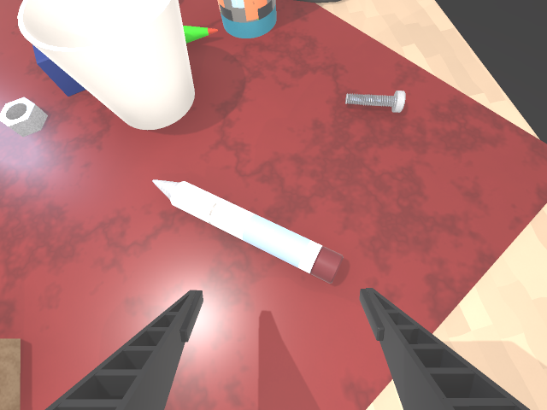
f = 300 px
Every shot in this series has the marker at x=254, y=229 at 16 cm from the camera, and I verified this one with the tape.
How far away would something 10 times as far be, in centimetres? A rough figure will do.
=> 160
